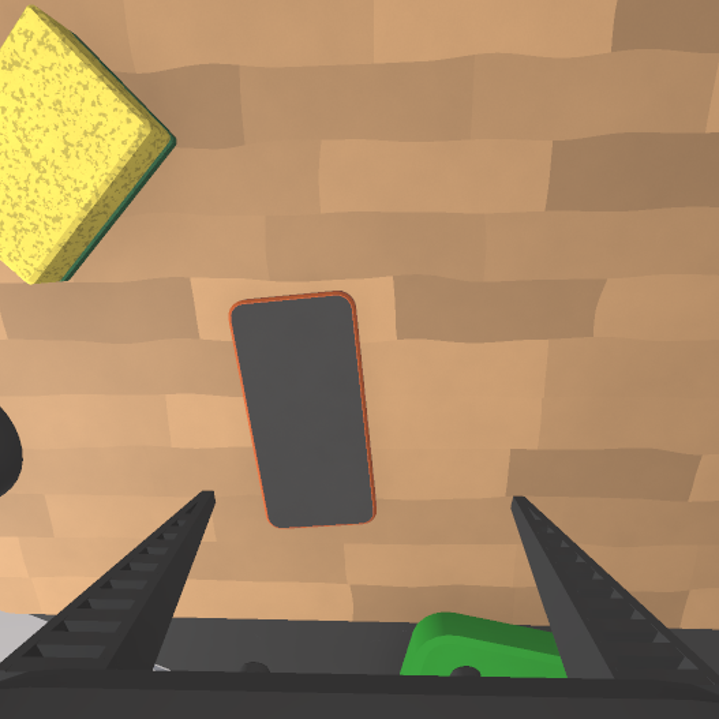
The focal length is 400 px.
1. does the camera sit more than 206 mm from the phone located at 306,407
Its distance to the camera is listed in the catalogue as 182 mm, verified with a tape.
no
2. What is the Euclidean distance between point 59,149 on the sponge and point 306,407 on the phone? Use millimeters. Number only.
131
